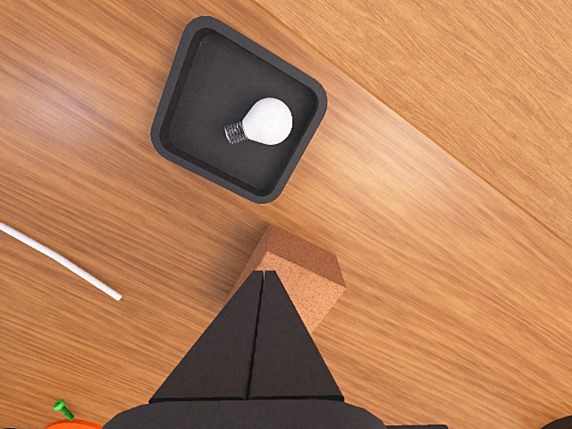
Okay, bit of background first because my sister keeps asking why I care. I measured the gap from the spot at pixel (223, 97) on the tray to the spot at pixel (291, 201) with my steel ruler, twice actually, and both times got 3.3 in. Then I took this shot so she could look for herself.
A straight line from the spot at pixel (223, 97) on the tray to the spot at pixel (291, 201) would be 3.3 in long.
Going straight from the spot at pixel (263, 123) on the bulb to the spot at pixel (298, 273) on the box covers 3.7 in.
